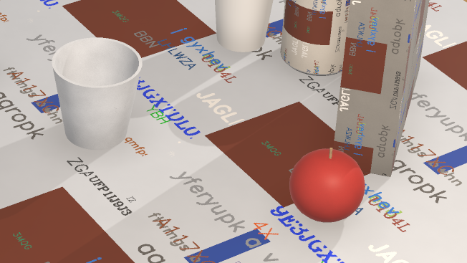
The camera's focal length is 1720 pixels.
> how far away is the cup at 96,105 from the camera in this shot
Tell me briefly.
Somewhere near 1.6 m.
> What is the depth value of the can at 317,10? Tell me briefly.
It's about 1.7 m away.
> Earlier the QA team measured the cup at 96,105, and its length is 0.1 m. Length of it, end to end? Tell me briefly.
The stated value is 0.1 m.
